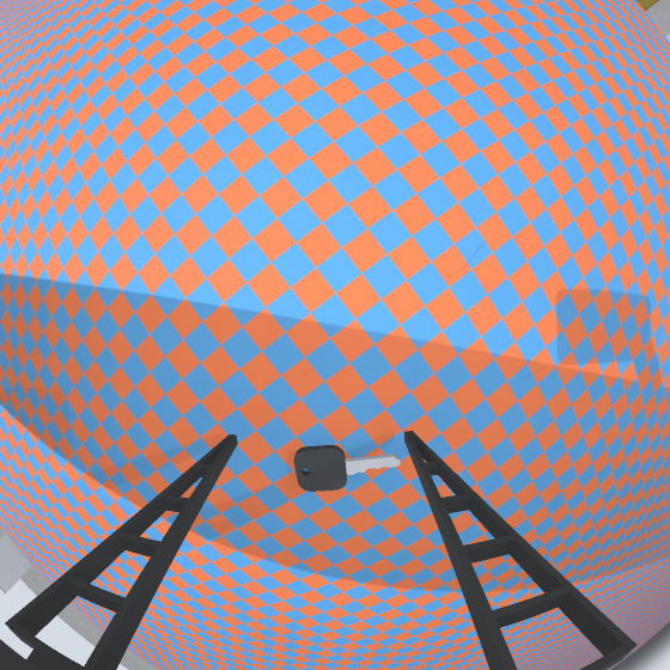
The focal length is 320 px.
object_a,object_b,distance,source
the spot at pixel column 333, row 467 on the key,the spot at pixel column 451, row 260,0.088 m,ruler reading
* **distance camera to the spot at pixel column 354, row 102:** 0.098 m.
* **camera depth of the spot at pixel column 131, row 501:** 0.126 m.
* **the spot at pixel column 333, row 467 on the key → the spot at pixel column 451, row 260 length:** 0.088 m.
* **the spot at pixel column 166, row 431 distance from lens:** 0.119 m.
